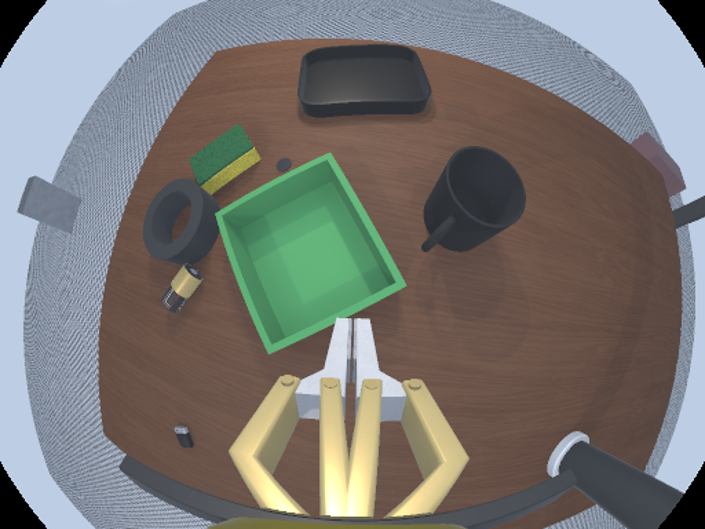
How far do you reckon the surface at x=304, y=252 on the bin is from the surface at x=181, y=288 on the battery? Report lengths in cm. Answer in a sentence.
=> A string stretched from the surface at x=304, y=252 on the bin to the surface at x=181, y=288 on the battery would measure 17 centimeters.
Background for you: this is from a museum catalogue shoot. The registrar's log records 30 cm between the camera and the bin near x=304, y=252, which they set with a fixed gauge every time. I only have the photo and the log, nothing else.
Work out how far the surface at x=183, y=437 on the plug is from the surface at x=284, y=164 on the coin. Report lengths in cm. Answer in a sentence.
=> From the surface at x=183, y=437 on the plug to the surface at x=284, y=164 on the coin it is 43 centimeters.
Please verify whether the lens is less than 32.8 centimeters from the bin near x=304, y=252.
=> Yes
